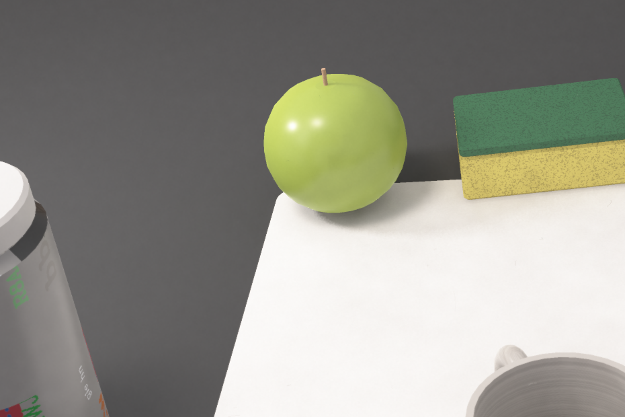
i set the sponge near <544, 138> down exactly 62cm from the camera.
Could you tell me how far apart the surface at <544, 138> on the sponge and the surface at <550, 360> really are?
about 20.9cm

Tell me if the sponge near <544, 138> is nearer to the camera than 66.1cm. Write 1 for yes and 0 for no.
1

